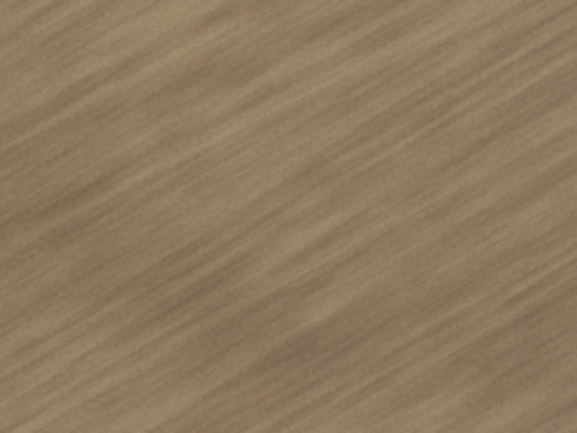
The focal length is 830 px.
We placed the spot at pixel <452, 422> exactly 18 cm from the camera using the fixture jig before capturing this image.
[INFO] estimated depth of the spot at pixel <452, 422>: 18 cm.
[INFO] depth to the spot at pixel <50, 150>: 17 cm.
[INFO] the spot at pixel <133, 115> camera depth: 17 cm.
